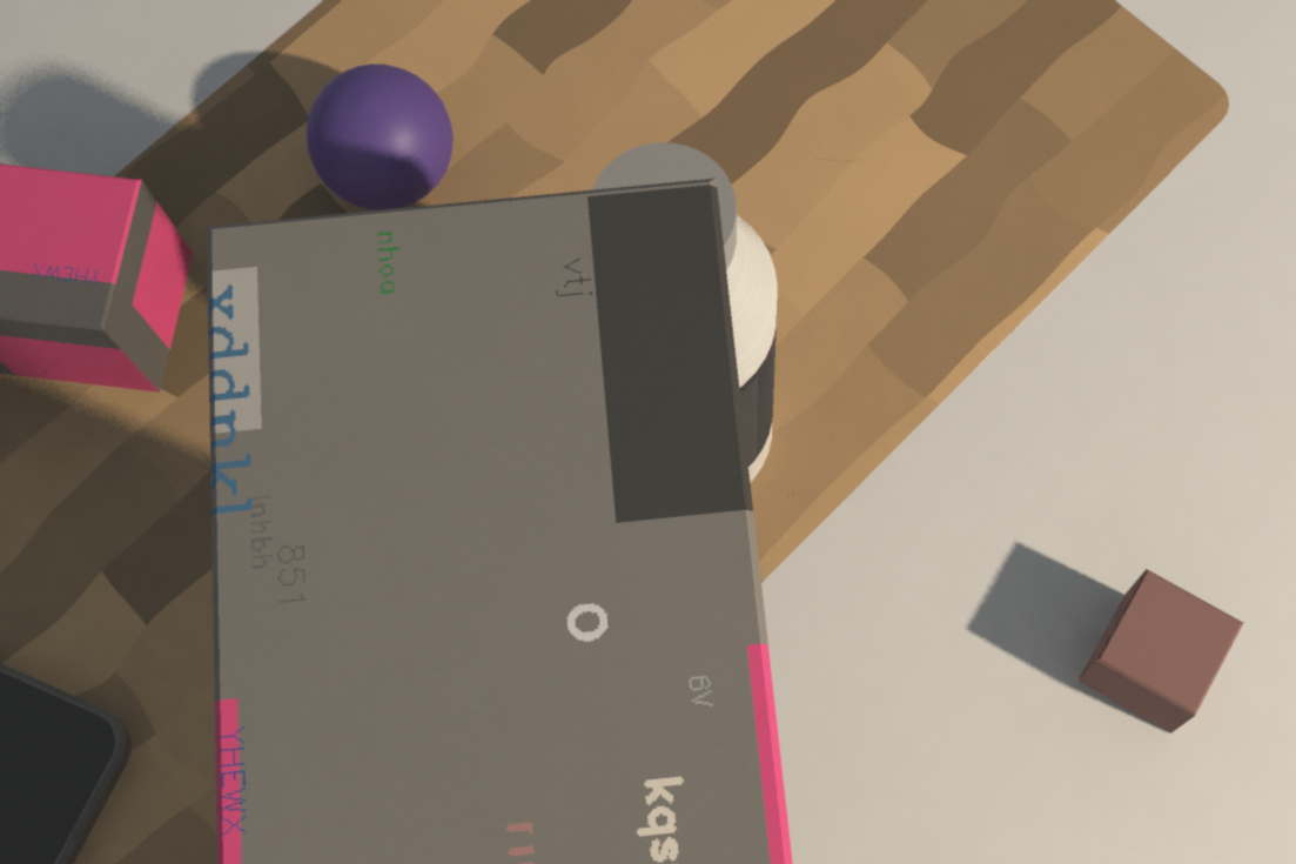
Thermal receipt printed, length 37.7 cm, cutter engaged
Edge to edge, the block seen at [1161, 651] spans 2.9 cm.
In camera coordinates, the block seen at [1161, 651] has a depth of 43.8 cm.
